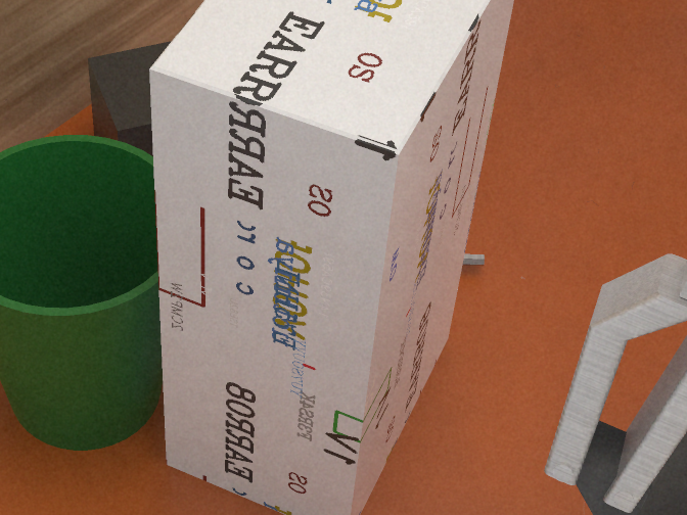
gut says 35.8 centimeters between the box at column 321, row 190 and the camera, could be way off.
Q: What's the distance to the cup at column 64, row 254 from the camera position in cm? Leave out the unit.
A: 51.4
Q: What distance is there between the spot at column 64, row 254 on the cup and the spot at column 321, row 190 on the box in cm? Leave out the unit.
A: 16.7
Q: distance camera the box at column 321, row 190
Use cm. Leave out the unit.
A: 37.6
